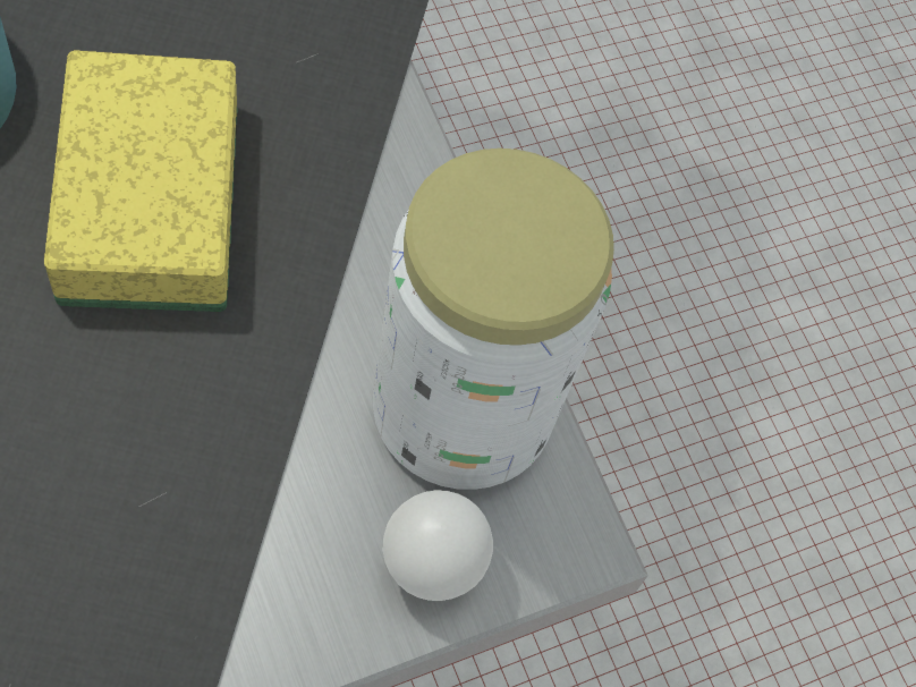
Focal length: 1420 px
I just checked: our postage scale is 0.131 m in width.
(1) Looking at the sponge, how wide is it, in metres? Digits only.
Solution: 0.071
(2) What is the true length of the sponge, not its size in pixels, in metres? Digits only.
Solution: 0.11
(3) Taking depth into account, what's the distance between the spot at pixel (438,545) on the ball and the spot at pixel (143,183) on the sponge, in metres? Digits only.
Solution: 0.196
